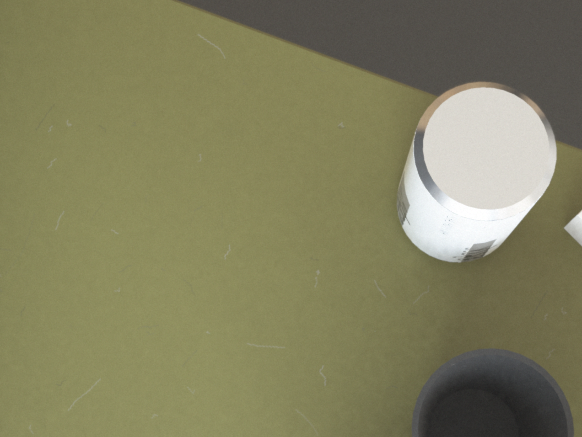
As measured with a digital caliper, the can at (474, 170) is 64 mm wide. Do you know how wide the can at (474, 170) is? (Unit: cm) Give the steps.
Physical span ≈ 6.4 cm (as stated)
There's nothing to calculate: the width is 6.4 cm.
